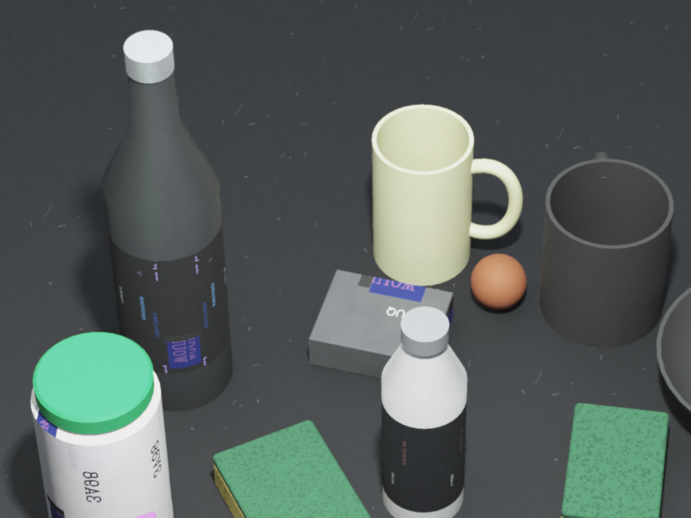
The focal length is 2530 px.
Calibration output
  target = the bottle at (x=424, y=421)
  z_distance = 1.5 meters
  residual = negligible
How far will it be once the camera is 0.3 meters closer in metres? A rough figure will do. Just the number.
1.2
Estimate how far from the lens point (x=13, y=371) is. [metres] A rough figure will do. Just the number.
1.7
